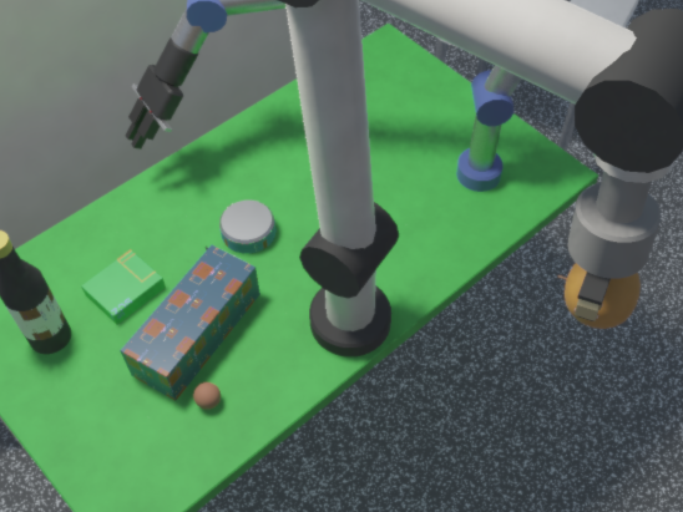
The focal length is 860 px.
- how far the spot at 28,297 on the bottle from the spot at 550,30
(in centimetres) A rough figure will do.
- Approximately 76cm
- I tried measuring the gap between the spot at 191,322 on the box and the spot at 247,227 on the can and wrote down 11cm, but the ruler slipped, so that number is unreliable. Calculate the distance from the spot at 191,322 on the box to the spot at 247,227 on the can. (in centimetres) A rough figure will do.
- Approximately 20cm
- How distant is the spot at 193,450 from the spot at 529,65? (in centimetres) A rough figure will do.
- Approximately 71cm
